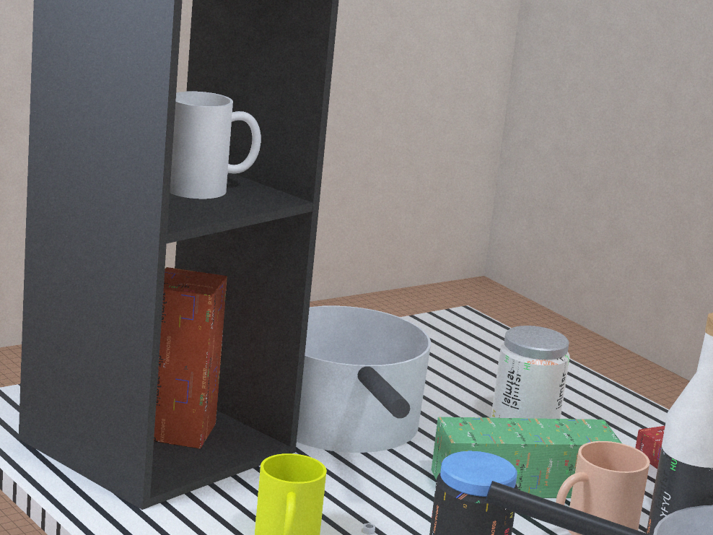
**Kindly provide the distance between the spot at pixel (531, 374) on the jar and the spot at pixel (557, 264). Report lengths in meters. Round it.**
3.3

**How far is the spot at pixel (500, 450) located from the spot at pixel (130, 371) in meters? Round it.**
0.4

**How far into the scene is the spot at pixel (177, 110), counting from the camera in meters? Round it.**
1.8

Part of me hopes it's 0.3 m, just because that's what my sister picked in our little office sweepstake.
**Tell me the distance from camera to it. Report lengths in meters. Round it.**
1.8

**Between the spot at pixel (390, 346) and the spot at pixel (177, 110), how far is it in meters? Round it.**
0.5

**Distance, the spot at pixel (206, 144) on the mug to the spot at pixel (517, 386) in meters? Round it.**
0.5

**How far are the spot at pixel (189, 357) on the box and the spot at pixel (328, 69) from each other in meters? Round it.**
0.4

